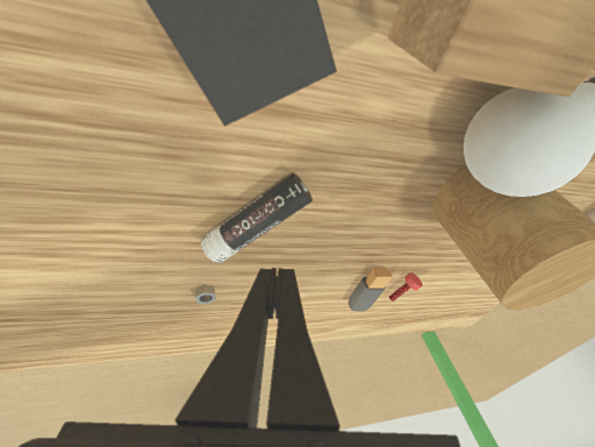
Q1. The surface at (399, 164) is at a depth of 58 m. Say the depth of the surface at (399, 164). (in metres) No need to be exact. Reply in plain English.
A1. 58 m can't be right. It looks like about 0.19 m.

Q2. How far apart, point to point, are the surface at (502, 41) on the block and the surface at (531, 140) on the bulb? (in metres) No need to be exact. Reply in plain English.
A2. About 0.05 m.

